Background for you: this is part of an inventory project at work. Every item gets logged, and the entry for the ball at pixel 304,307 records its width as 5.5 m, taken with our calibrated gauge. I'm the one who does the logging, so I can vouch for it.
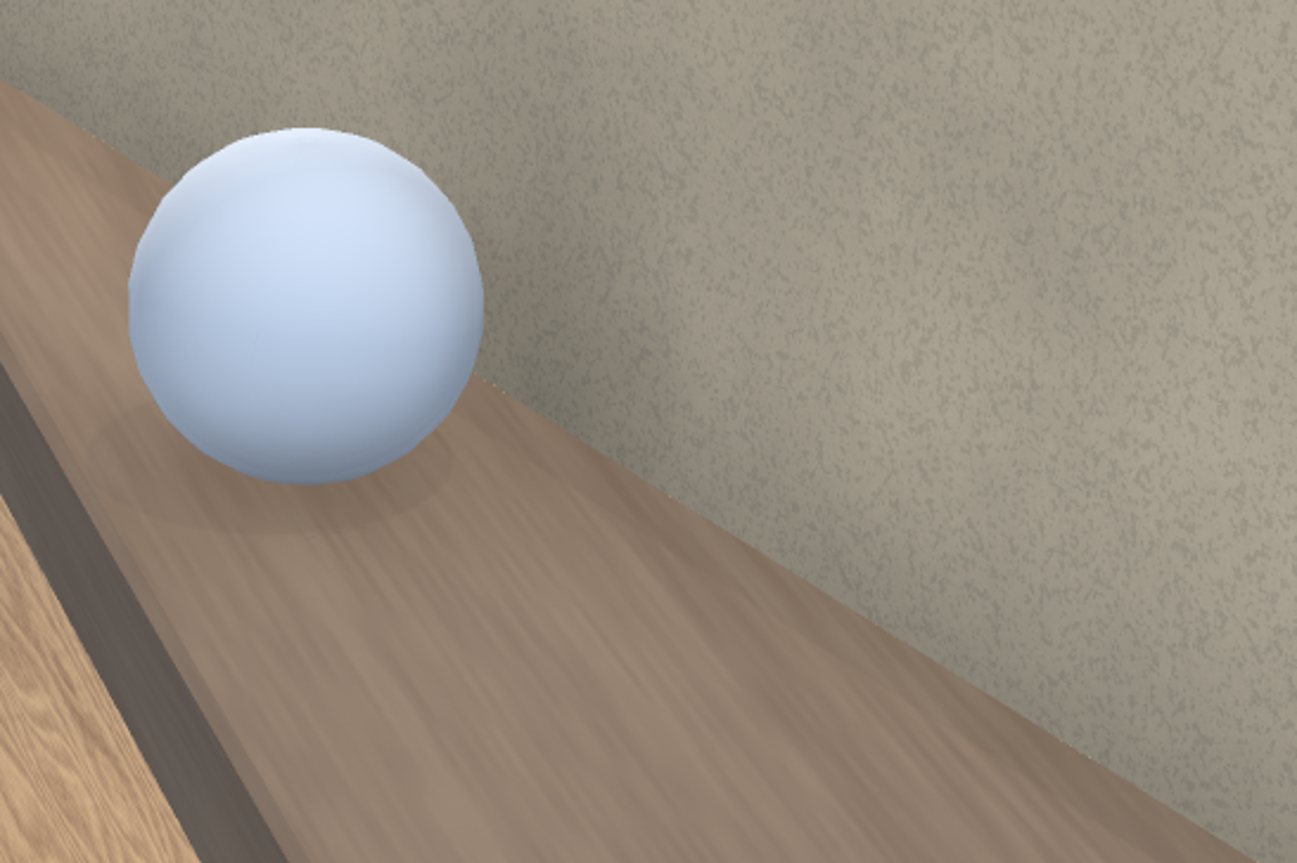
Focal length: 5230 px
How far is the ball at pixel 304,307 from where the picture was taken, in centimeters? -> 80.5 centimetres
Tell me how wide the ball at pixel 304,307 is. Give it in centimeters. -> 5.5 m can't be right. It looks like about 5.5 centimetres.
